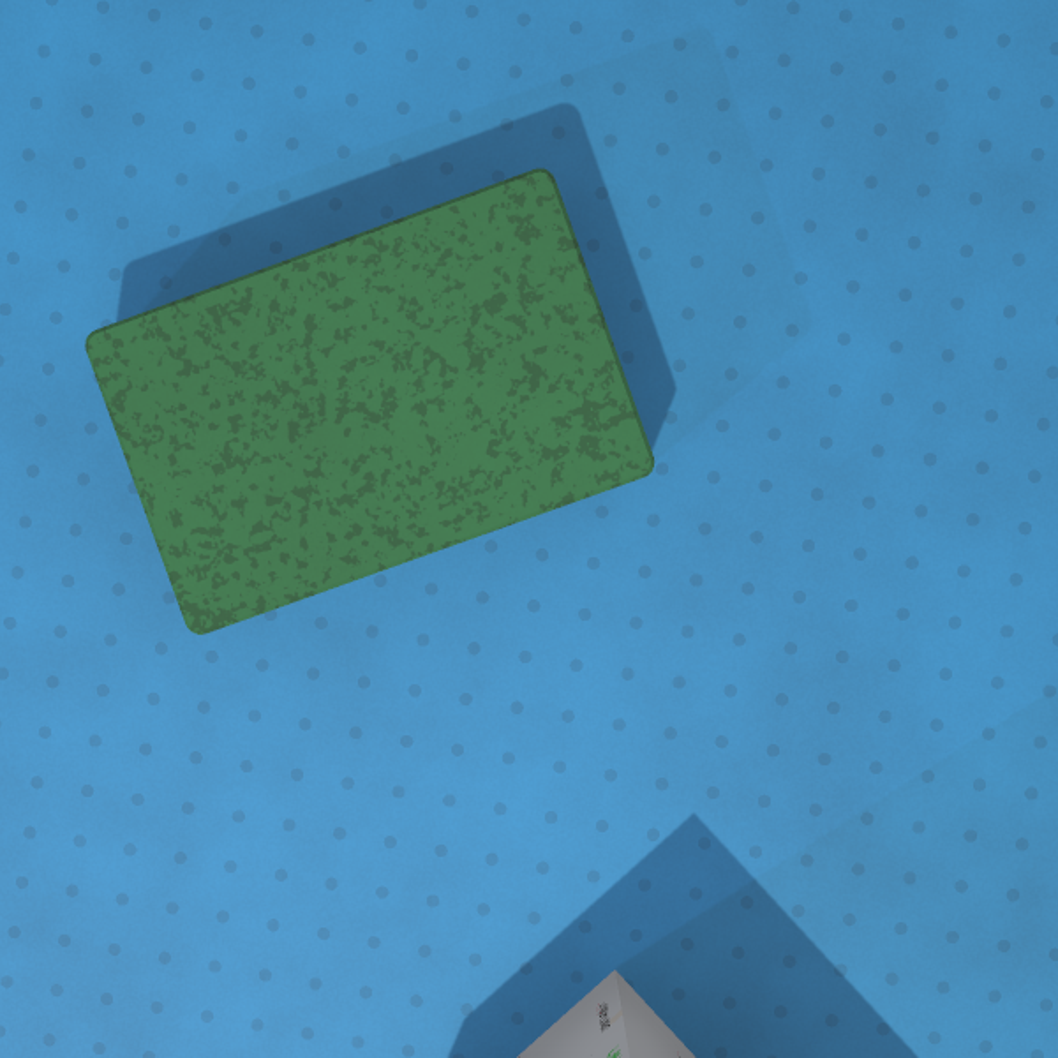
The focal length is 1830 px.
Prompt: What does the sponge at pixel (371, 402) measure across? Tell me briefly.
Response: 7.1 cm

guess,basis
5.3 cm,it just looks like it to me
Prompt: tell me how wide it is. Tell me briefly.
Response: Just about 7.1 cm.

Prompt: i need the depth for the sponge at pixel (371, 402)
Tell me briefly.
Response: Close to 40.6 cm.

